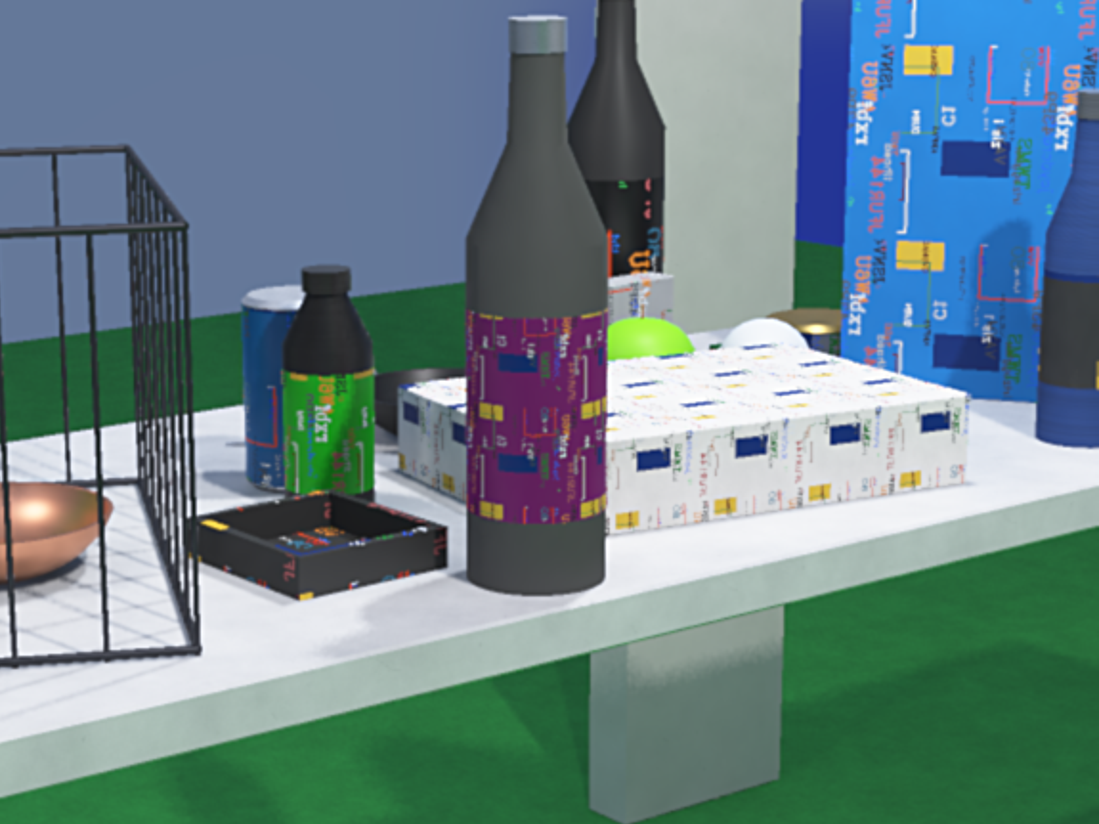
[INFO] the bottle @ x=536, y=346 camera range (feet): 4
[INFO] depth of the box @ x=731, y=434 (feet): 5
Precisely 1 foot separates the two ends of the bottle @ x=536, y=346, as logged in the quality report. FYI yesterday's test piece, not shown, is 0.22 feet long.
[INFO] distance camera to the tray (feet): 5
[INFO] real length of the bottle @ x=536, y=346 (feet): 1
